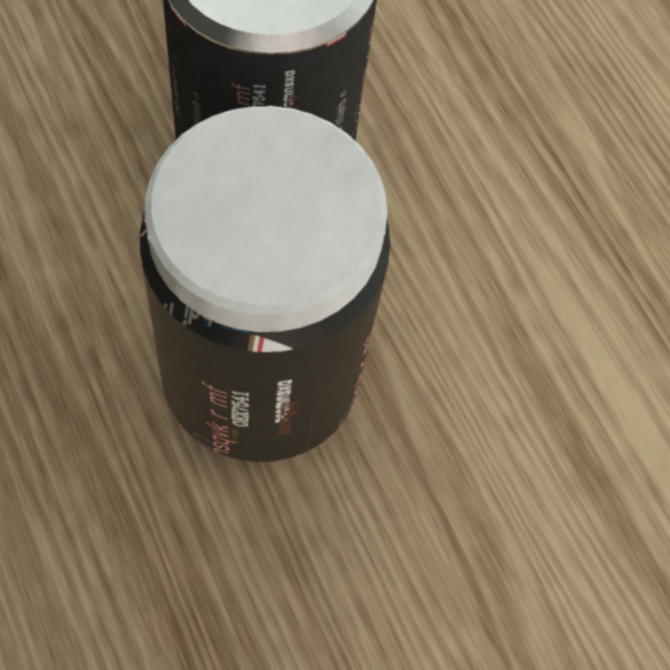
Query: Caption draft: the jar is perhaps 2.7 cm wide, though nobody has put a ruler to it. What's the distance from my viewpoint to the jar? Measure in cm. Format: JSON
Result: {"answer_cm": 31.9}
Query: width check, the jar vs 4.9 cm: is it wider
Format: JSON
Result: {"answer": true}
